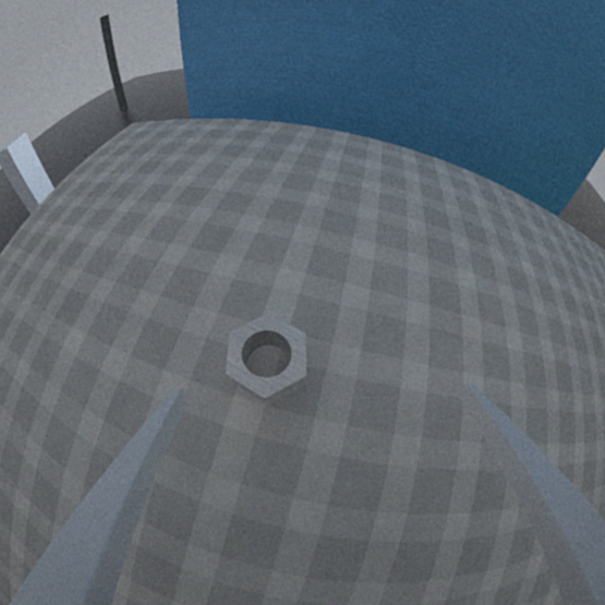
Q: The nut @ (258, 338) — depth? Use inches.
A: 5.6 in.
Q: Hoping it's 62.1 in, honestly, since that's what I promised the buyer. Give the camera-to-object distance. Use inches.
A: 5.6 in.
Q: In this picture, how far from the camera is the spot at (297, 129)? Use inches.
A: 11.9 in.
